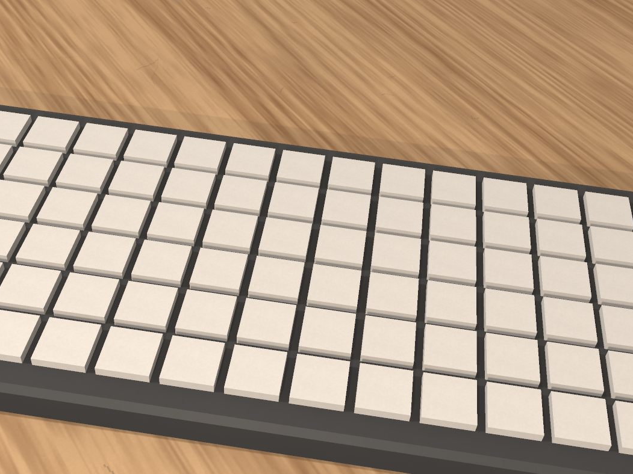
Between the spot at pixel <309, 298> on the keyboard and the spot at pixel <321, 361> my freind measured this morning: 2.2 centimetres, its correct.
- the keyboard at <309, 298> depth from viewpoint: 24.5 centimetres
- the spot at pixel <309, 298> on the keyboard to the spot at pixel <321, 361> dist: 2.2 centimetres
